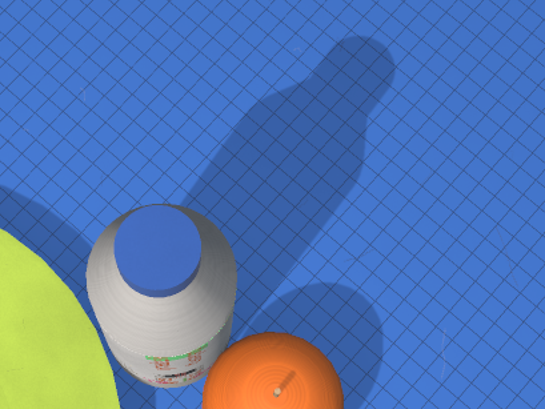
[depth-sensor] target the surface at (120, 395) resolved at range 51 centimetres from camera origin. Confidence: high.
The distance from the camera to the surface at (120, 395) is 51 centimetres.
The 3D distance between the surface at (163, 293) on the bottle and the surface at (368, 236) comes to 15.8 centimetres.
